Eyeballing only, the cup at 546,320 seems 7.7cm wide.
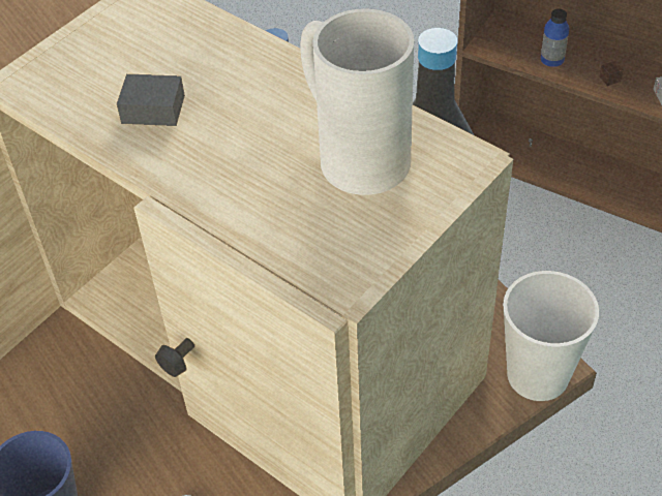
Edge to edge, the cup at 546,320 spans 7.2cm.
